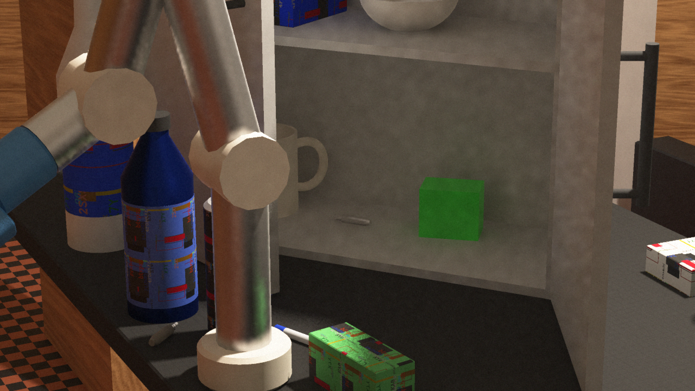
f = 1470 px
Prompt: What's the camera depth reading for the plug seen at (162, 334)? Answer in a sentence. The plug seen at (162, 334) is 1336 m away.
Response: I think there's been a mix-up: it looks like 1336 mm, not 1336 m.

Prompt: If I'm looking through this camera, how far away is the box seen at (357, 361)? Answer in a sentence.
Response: I'd estimate 1196 mm.

